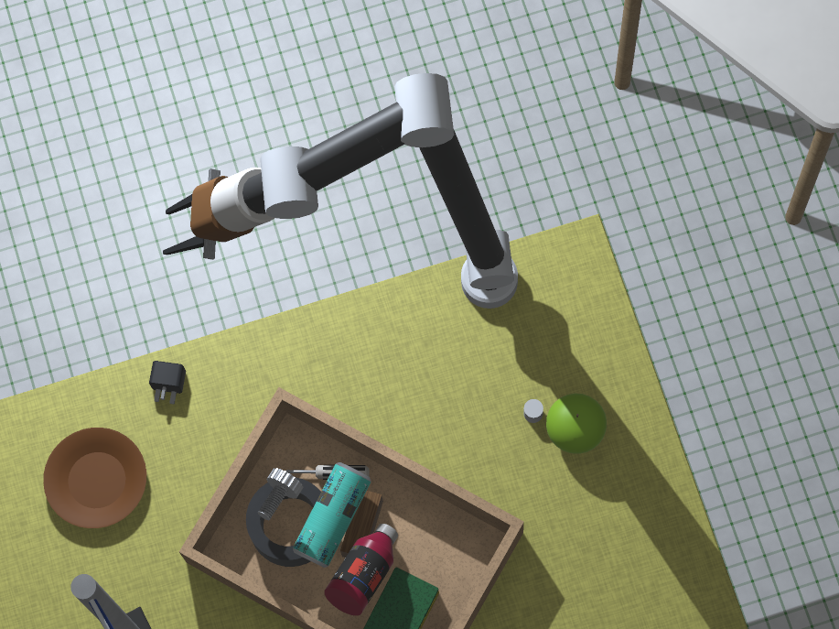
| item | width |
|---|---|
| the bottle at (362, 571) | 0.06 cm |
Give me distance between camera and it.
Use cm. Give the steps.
0.06 cm can't be right, so I'll go by the picture.
Real size ≈ 5.7 cm
Edge pixels: (347, 556), (383, 579)
Apparent size = √((383 - 347)² + (579 - 556)²) = 43 px
Focal length ≈ 2310 px
Depth = focal length · real size / apparent size = 2310 · 5.7 / 43 = 306.2 cm
